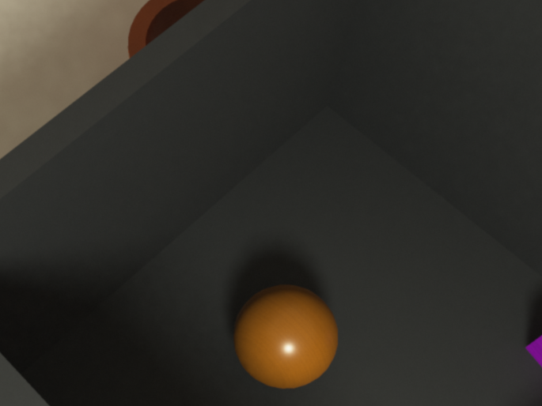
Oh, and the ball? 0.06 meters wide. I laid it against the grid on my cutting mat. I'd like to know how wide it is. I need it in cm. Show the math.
Real size = 6.0 cm (your figure)
There's nothing to calculate: the width is 6.0 cm.
